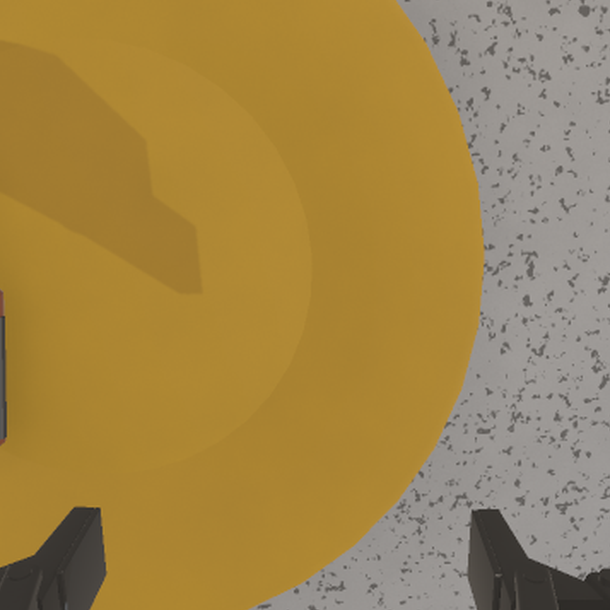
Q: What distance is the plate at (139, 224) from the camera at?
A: Around 23.4 centimeters.
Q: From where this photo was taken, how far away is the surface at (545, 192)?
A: The depth is 23.7 centimeters.
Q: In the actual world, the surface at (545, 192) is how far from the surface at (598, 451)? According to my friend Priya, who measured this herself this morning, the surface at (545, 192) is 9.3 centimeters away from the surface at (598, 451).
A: It's 9.3 centimeters.
